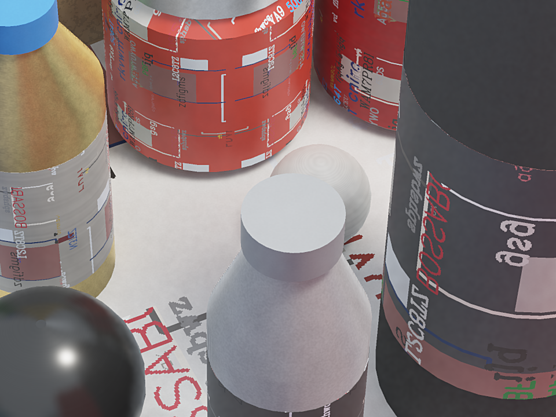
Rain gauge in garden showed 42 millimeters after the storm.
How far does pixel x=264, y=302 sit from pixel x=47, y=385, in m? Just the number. 0.102
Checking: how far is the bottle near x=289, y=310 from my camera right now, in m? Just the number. 0.581
